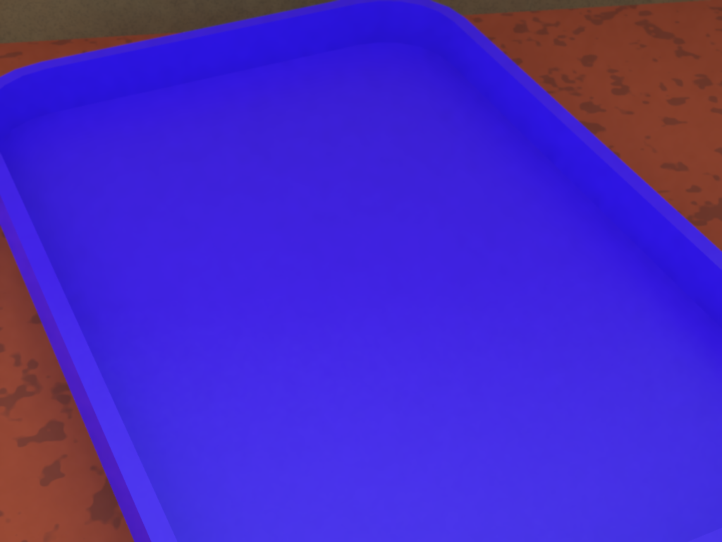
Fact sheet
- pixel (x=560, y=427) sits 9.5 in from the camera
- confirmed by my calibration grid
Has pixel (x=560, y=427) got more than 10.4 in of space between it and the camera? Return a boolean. False
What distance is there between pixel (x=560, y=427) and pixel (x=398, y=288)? 2 in.
